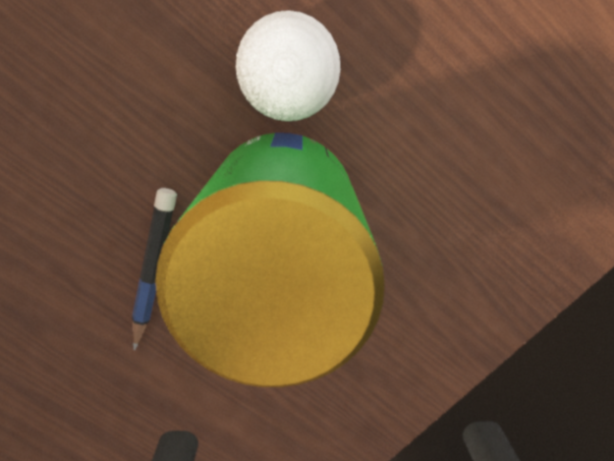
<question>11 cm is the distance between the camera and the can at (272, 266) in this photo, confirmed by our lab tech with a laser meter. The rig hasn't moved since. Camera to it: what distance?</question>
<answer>11 cm</answer>
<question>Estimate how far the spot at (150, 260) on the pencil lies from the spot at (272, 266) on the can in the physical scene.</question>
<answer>10 cm</answer>
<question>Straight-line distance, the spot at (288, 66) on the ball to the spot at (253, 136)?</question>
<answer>4 cm</answer>
